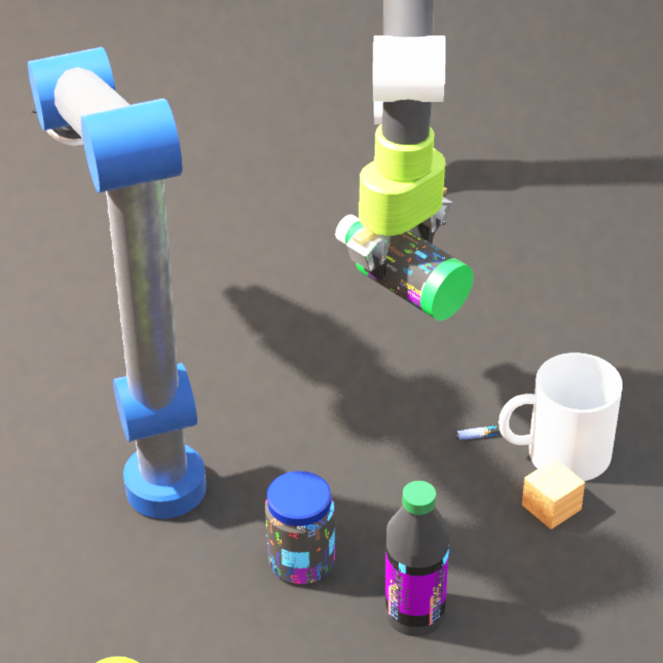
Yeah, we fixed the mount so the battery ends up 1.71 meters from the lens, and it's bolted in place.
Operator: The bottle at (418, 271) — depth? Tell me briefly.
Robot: 1.56 meters.
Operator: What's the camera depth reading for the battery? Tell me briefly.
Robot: Based on your figure, 1.71 meters.
